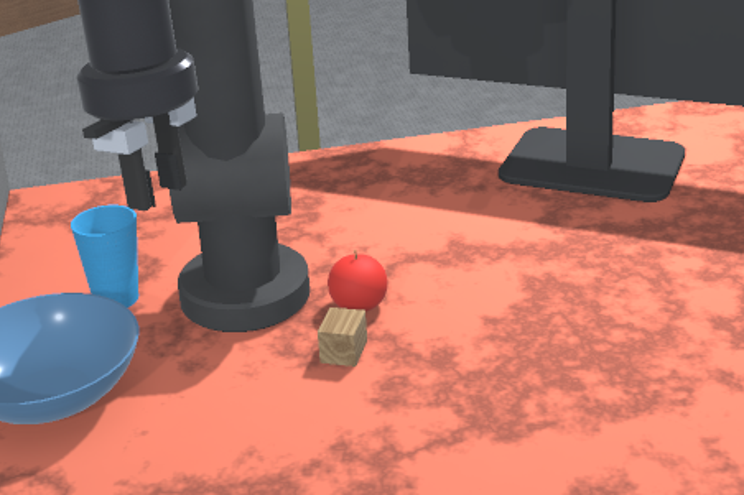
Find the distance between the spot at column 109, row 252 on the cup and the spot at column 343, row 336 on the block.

Estimated: 27.9cm.

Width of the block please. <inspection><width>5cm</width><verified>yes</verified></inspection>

According to the information above, 5cm.

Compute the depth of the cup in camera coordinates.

The depth is 128.7cm.

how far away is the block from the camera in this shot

The depth is 118.6cm.

